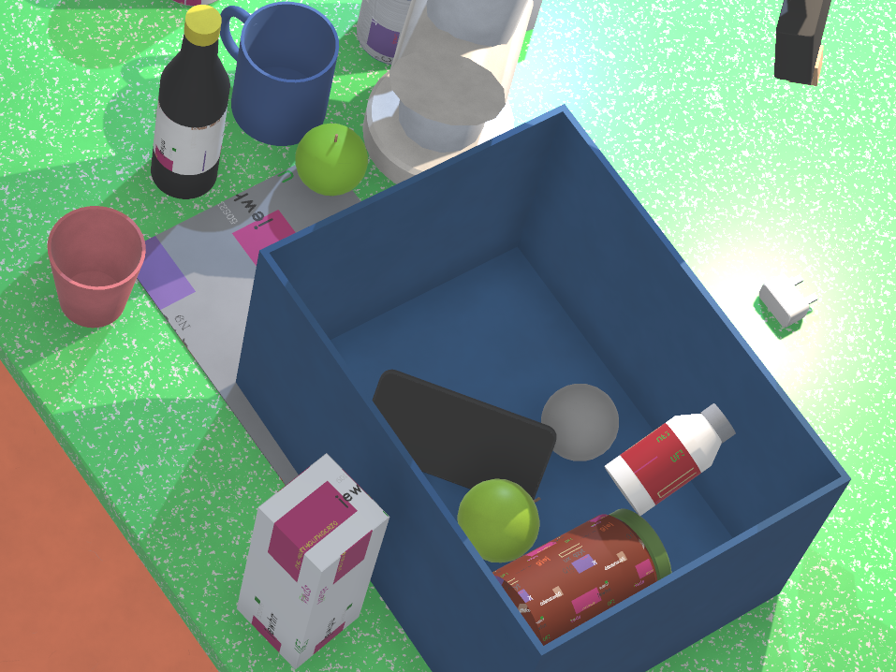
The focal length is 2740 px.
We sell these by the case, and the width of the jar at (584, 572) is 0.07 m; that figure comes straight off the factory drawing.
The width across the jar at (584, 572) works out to 0.07 m.
